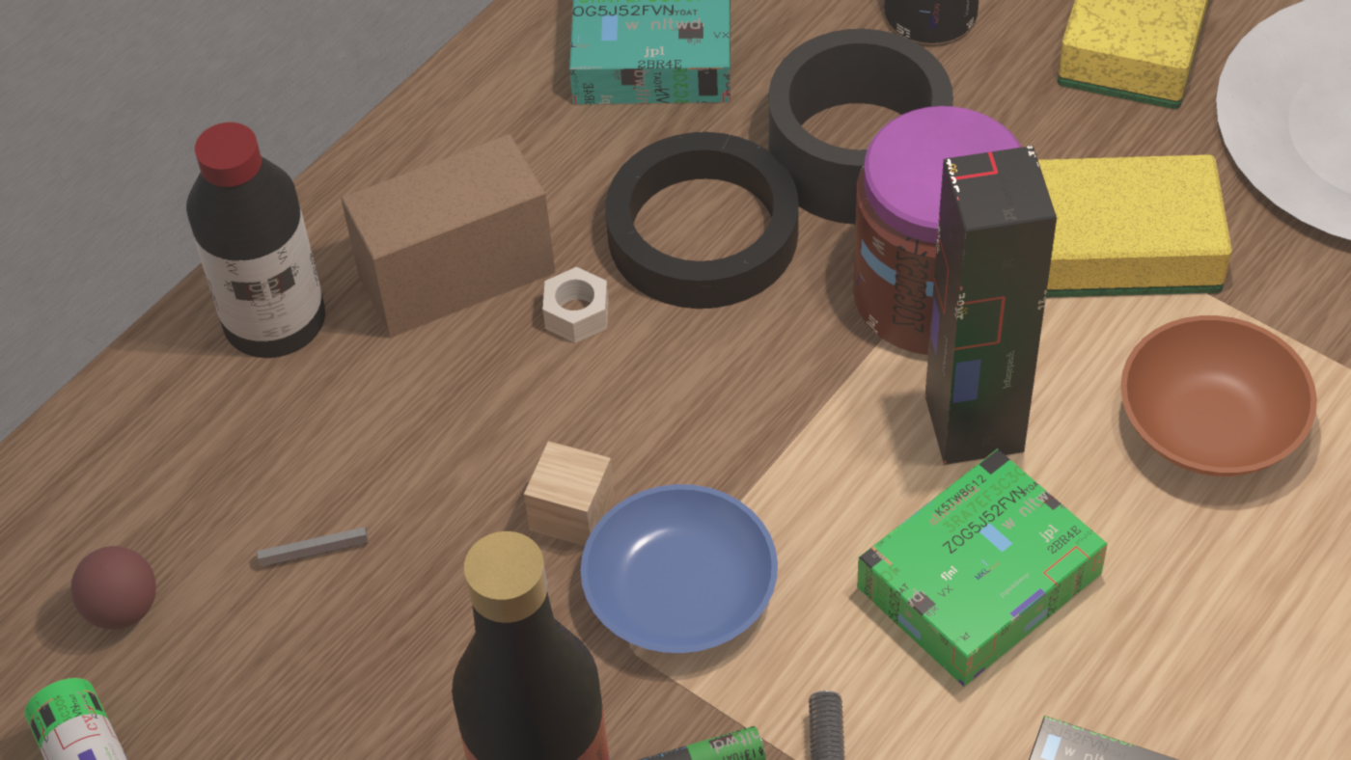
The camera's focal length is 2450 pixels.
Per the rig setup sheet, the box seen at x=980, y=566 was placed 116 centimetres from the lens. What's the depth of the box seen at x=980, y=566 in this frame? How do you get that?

Depth ≈ 116.0 cm (given)
No estimate is needed, so the answer is 116.0 cm.
